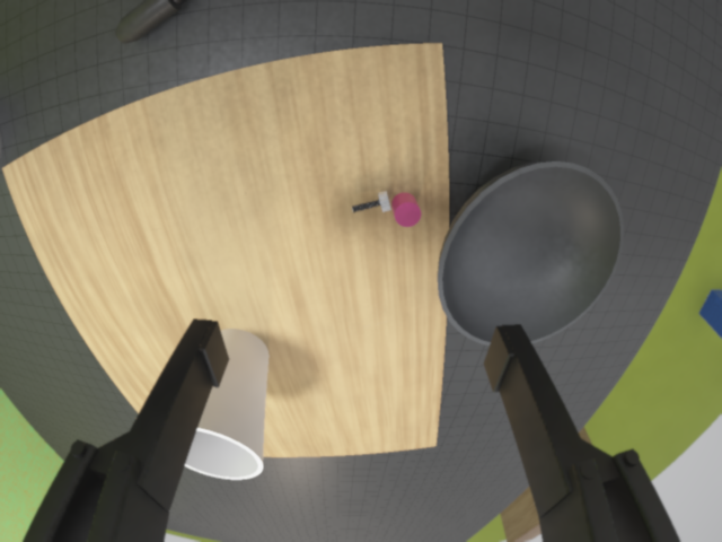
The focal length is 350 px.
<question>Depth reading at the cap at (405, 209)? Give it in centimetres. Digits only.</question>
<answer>19.3</answer>
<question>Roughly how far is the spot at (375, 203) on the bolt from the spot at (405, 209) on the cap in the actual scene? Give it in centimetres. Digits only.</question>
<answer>1.9</answer>
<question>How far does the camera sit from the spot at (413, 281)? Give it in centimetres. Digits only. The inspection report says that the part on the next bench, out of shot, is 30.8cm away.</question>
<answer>24</answer>
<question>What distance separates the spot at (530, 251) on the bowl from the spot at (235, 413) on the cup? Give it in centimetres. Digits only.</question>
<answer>22.3</answer>
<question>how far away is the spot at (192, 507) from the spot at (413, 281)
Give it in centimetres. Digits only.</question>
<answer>65.4</answer>
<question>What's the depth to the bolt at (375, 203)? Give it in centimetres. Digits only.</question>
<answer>20.1</answer>
